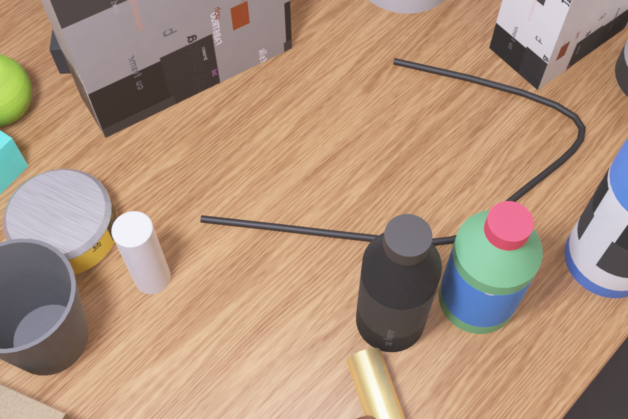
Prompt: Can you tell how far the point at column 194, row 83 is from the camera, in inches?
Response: Its depth is about 29 inches.

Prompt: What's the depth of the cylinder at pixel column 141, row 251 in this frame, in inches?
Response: That's 23 inches.

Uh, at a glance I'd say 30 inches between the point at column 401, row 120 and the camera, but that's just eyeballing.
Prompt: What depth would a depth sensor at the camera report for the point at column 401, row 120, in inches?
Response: Roughly 29 inches from the viewpoint.

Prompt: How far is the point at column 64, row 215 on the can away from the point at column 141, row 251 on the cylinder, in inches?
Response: Close to 4 inches.

